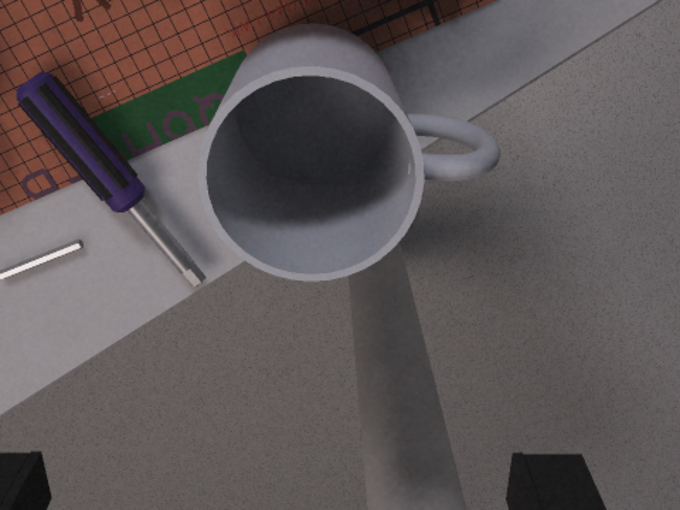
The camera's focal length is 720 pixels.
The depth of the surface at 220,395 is 135.1 centimeters.
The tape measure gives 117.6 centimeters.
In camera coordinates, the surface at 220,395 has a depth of 117.6 centimeters.
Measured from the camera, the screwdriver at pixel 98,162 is 29 centimeters away.
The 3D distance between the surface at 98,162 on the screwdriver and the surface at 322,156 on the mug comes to 9.1 centimeters.
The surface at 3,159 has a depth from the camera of 30.6 centimeters.
